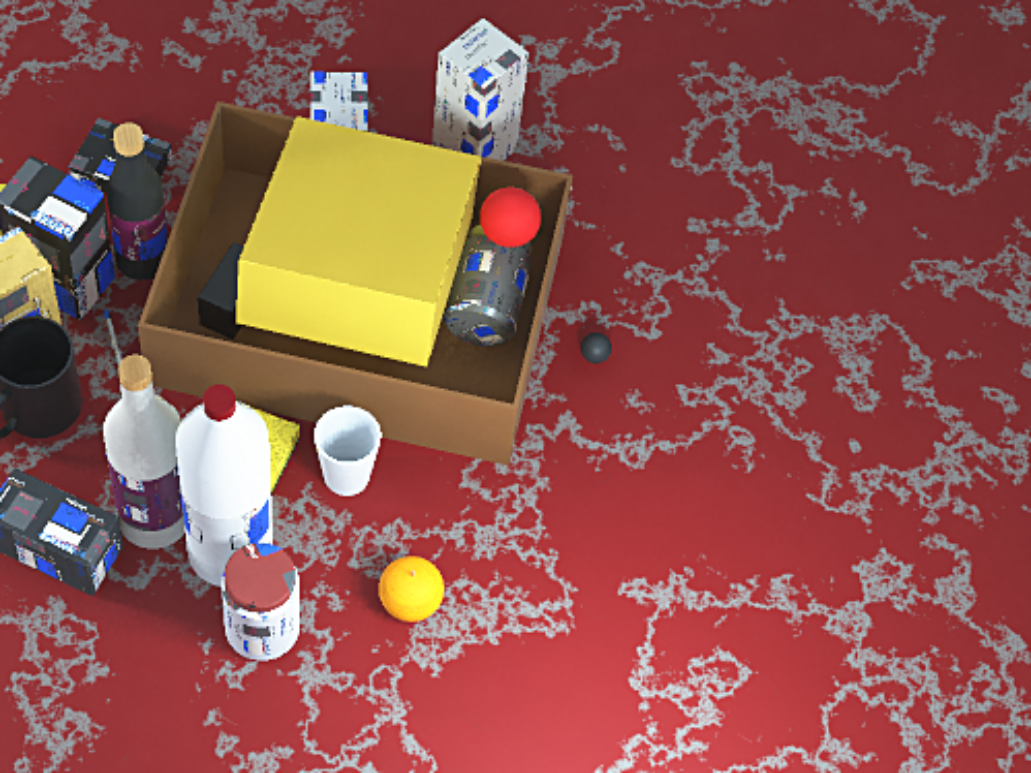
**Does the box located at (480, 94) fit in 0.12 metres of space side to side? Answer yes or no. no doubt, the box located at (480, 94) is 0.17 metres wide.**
no

